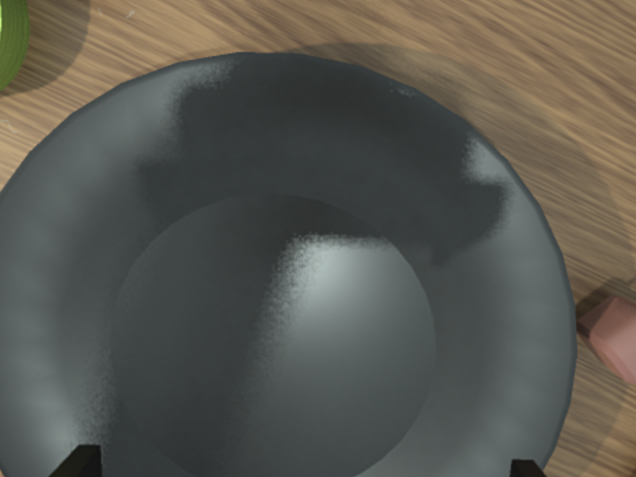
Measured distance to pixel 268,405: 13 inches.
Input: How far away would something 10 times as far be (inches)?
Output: 130 inches.
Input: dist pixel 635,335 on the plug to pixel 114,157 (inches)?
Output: 12.2 inches.
